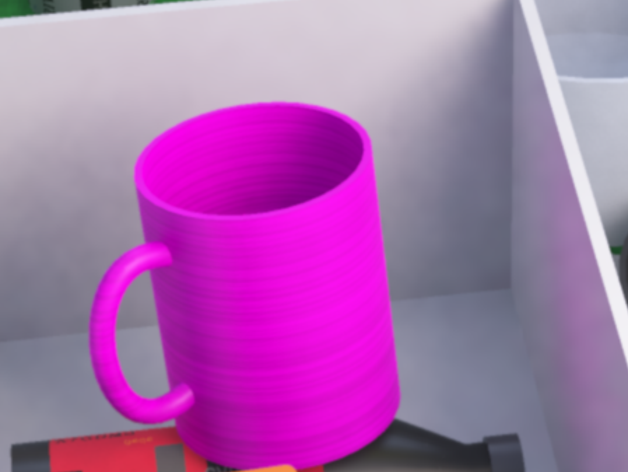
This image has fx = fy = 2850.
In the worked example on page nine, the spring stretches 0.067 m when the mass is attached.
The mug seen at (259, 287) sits 1.042 m from the camera.
